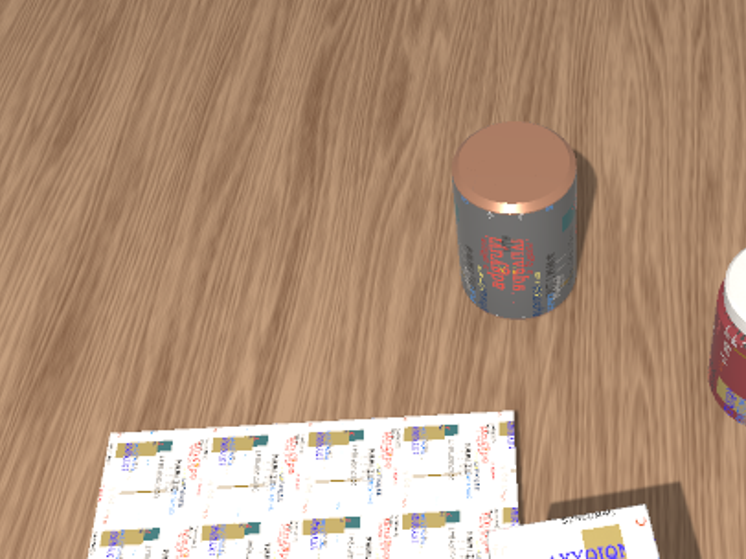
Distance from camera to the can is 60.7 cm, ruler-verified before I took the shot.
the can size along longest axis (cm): 9.4
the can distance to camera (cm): 60.7
